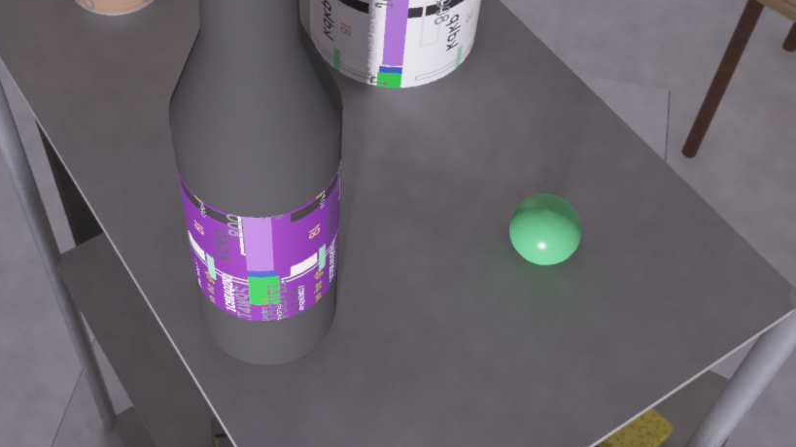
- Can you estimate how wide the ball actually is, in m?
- 0.03m
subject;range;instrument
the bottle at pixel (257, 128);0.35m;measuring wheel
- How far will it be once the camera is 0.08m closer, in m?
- 0.27m
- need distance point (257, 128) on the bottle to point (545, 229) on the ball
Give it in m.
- 0.178m
